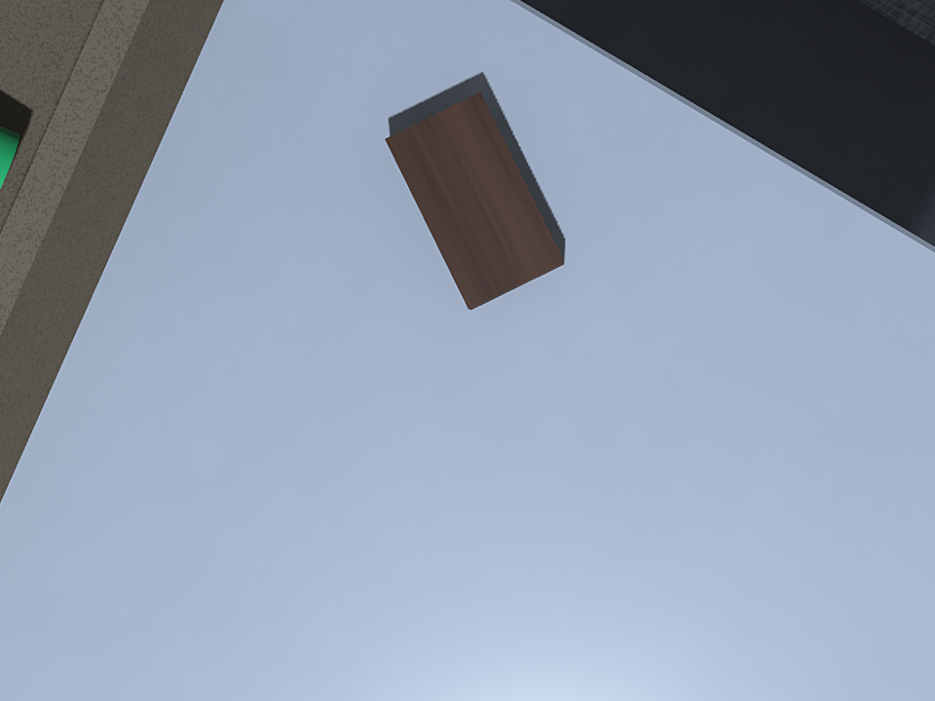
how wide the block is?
~3.3cm
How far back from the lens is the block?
~56cm
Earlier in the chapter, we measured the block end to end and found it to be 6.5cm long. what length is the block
6.5cm
